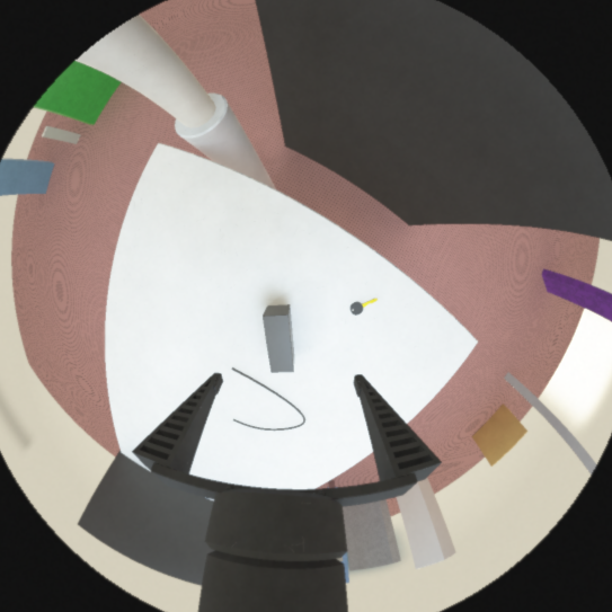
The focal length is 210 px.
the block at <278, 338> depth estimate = 0.27 m.
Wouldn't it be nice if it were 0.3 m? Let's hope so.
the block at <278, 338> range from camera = 0.27 m.
